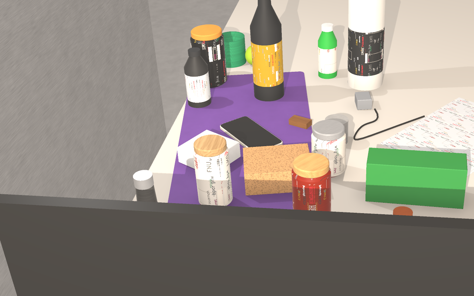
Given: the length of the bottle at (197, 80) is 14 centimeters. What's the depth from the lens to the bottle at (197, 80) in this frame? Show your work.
Physical span ≈ 14.0 cm (given)
Opposite edges: (193, 47), (200, 107)
Span in pixels = sqrt((200 - 193)^2 + (107 - 47)^2) = 60 px
Focal length ≈ 710 px
Distance = focal length * physical span / span in pixels = 710 * 14.0 / 60 = 165.7 cm
